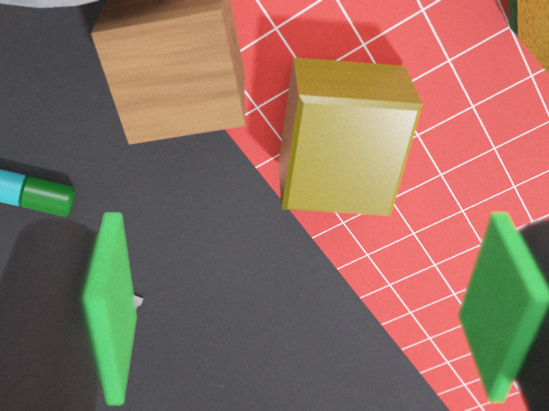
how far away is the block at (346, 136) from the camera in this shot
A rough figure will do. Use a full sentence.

The camera depth at the block at (346, 136) is 16 cm.

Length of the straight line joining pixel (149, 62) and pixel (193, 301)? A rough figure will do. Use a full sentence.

A string stretched from pixel (149, 62) to pixel (193, 301) would measure 11 cm.

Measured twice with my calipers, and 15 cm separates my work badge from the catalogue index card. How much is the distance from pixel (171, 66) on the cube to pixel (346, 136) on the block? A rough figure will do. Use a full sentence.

As the crow flies, pixel (171, 66) on the cube to pixel (346, 136) on the block is 5 cm.

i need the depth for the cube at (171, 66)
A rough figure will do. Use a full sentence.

The cube at (171, 66) has a depth from the camera of 14 cm.

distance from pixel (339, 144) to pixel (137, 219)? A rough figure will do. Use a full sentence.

In the real scene, pixel (339, 144) and pixel (137, 219) are separated by 8 cm, point to point.

